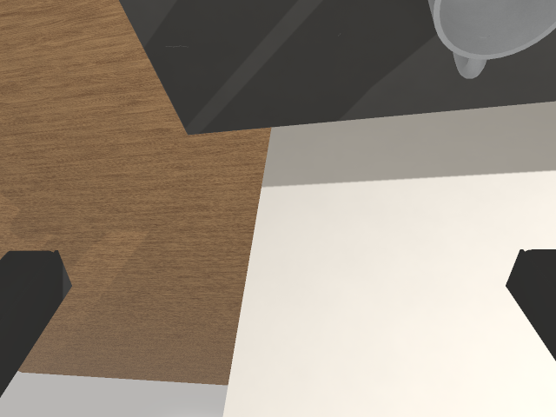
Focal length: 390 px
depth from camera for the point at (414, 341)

54.5 centimetres.

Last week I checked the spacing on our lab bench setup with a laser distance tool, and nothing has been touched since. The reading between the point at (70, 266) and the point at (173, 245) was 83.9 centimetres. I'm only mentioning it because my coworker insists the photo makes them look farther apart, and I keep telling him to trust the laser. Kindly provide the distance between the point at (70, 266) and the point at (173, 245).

83.9 centimetres.

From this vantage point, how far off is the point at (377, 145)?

82.6 centimetres.

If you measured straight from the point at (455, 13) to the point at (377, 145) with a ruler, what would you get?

57.4 centimetres.

